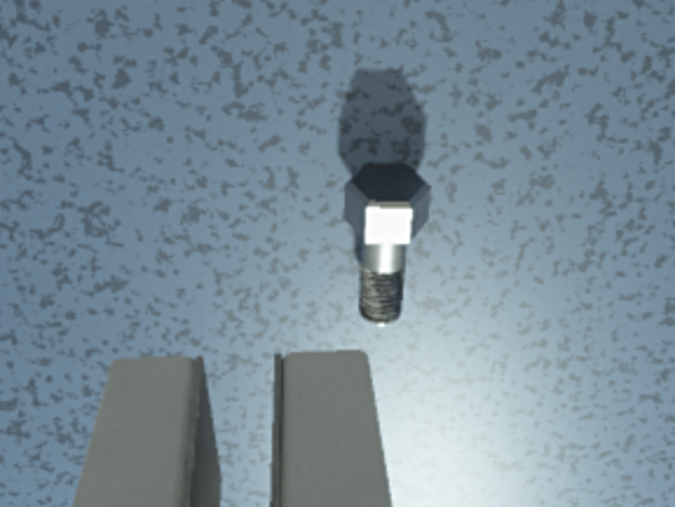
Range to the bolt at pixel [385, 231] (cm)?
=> 19.9
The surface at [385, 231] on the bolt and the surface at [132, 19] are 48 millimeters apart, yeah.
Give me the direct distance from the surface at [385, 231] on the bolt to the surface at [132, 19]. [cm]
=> 4.8
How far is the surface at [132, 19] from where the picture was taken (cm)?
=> 17.4
